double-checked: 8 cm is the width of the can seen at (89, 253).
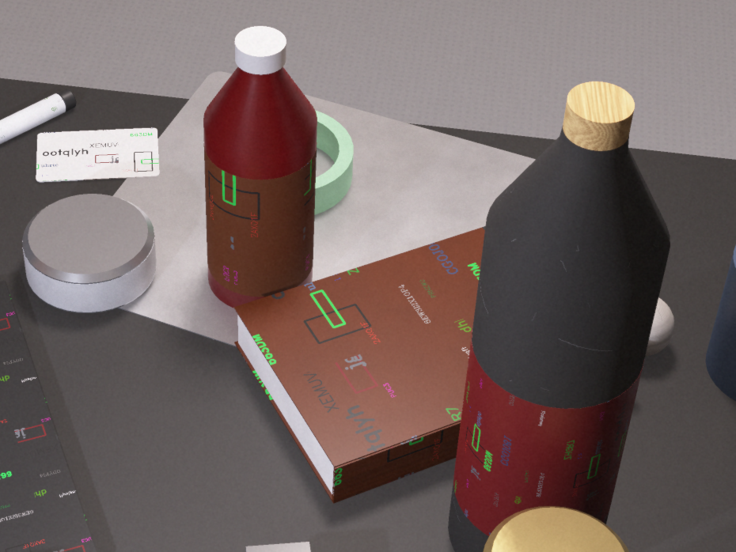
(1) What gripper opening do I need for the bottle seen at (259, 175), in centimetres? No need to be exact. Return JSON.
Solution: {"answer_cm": 7}
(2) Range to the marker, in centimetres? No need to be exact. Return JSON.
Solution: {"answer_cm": 115}
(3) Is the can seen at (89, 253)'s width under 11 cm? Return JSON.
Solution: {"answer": true}
